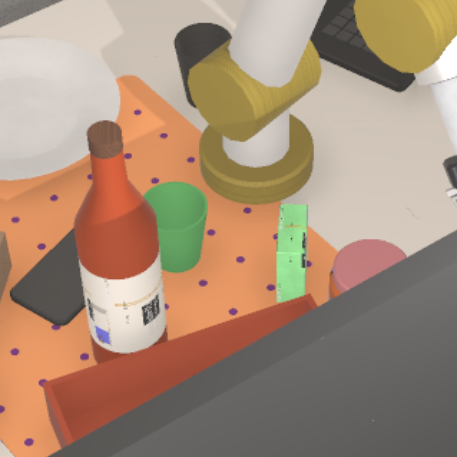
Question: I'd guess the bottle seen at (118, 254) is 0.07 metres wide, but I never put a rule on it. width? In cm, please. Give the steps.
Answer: Depth ~ 141.9 cm
Endpoints: (76, 245), (157, 234)
Size in pixels = sqrt((157 - 76)**2 + (245 - 234)**2) = 82 px
Focal length ~ 1560 px
Real size = depth * size in pixels / focal length = 141.9 * 82 / 1560 = 7.5 cm
